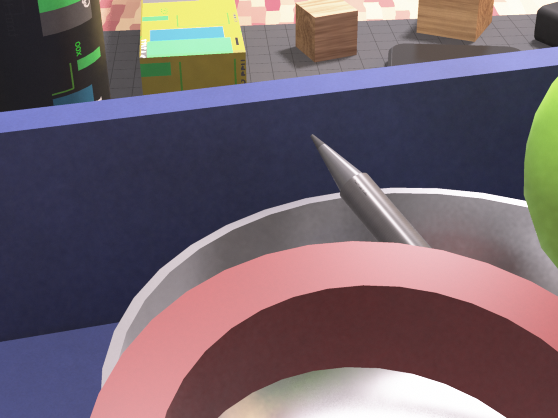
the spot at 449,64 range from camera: 29.8 centimetres
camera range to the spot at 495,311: 16.8 centimetres
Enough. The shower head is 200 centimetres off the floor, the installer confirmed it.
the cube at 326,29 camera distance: 48.4 centimetres
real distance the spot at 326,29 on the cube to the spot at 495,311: 33.5 centimetres
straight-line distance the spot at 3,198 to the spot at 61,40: 10 centimetres
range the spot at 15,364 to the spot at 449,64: 16.3 centimetres
